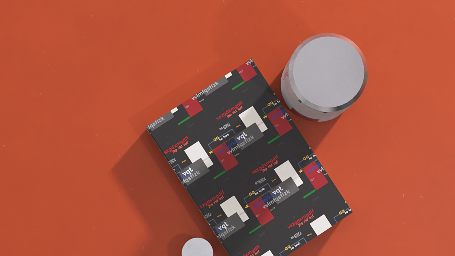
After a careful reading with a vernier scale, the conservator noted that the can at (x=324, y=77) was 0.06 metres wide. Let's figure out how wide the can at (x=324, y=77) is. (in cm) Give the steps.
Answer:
Real size = 6.0 cm (as stated)
So the width is 6.0 cm.
